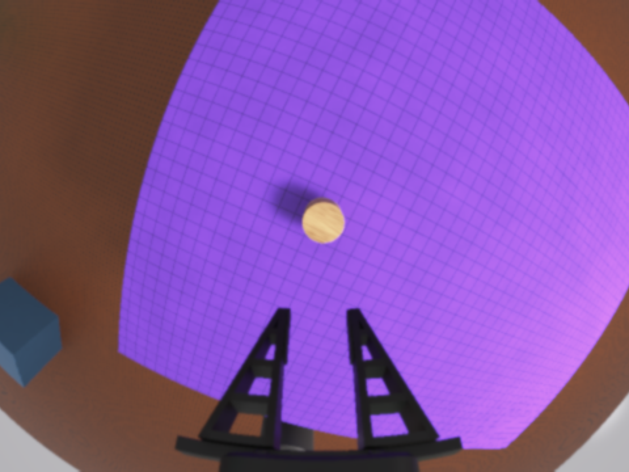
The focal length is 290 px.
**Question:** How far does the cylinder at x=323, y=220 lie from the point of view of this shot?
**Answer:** 0.247 metres

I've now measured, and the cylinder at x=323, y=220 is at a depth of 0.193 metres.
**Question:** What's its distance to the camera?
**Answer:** 0.193 metres

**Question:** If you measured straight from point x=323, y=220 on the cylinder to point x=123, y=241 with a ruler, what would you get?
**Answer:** 0.98 metres

